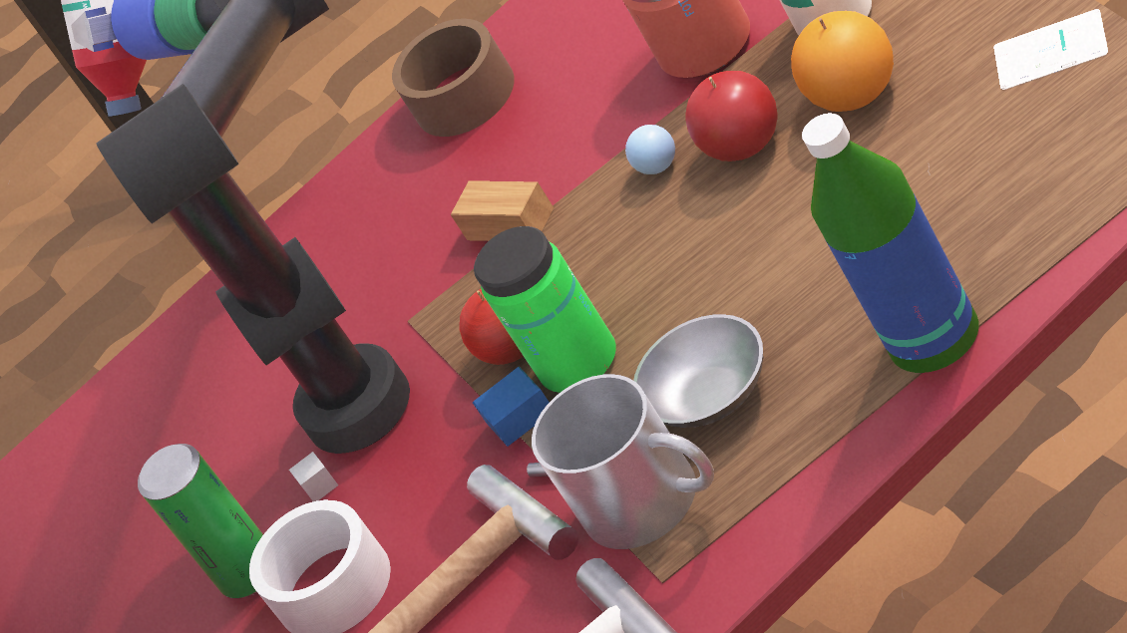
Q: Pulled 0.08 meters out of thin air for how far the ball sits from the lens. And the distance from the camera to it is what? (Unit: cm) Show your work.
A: True span: about 3.9 cm
Edge pixels: (625, 149), (674, 149)
Apparent span = 674 - 625 = 49 px
Focal length: about 3350 px
Depth = focal length * true span / apparent span = 3350 * 3.9 / 49 = 266.6 cm
